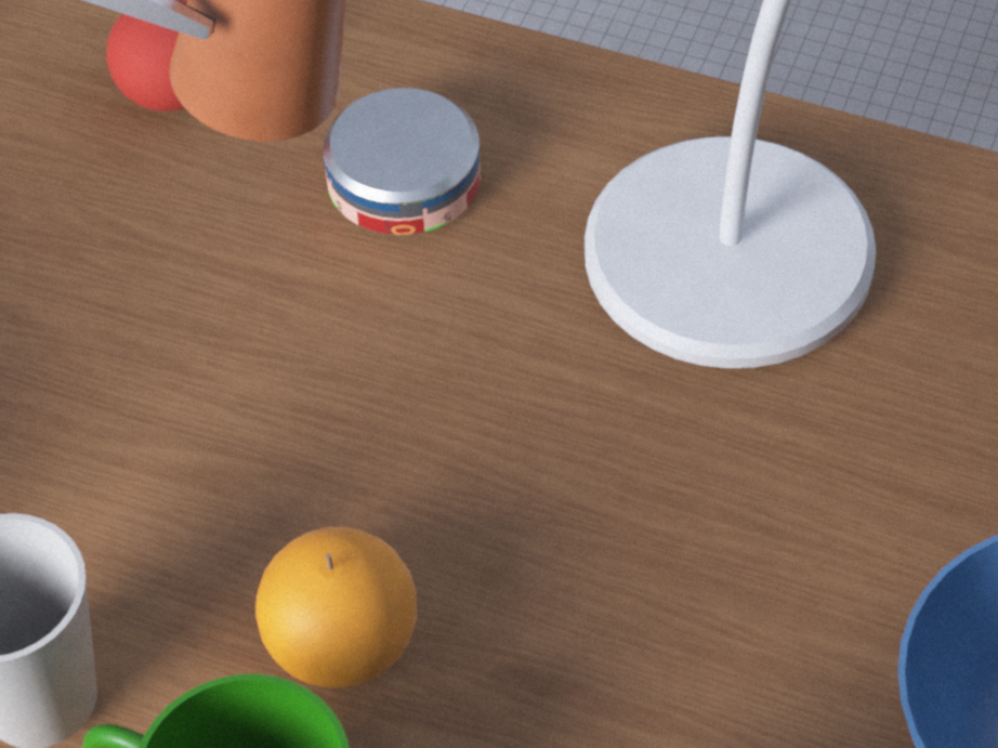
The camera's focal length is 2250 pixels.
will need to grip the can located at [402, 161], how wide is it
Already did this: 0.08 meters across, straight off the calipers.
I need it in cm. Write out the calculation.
Physical span ≈ 8.0 cm (given)
So the width is 8.0 cm.
